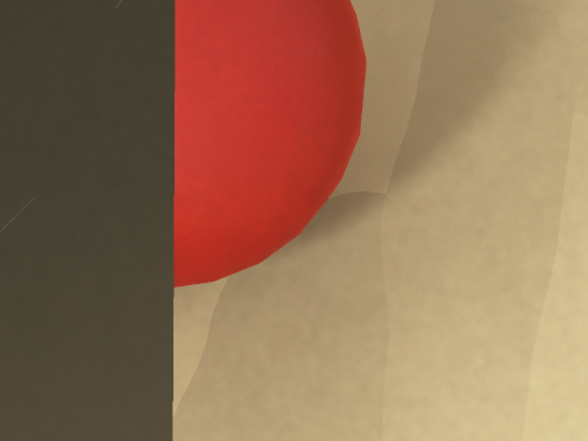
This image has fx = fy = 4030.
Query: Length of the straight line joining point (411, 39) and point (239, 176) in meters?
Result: 0.07 meters.
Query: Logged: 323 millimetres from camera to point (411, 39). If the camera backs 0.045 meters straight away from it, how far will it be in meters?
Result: 0.368 meters.
